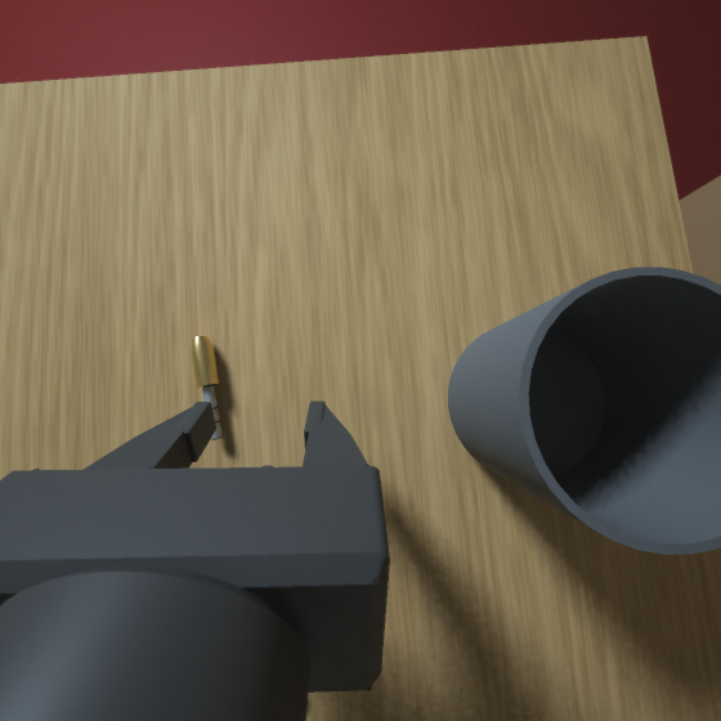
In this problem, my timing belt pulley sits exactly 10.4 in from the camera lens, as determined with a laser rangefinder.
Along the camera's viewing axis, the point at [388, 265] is 7.8 in out.
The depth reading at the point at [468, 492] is 7.2 in.
